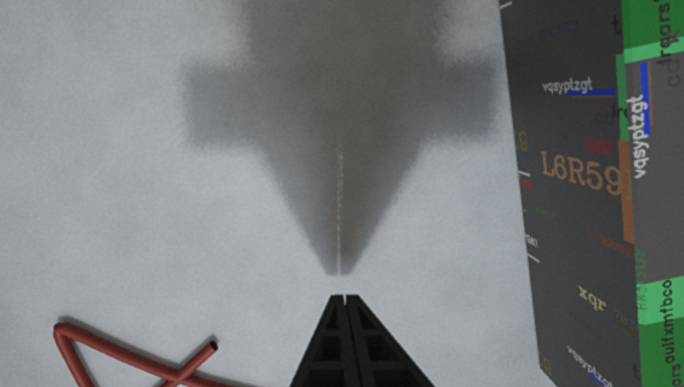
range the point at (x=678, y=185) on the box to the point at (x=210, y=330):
13.2 cm.
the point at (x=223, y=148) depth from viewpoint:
11.4 cm.
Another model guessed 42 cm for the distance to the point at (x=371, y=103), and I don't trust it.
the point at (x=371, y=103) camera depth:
11.6 cm.
